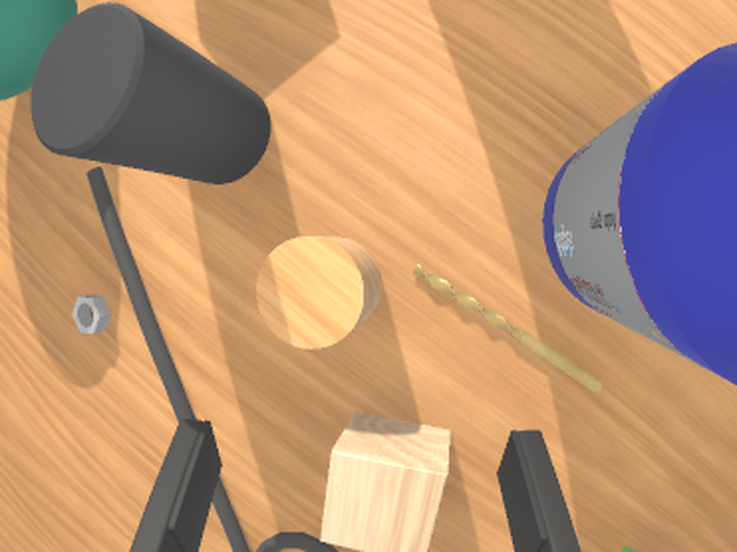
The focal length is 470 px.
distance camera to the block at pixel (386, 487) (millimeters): 106
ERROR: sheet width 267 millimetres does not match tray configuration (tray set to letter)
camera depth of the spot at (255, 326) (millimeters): 140
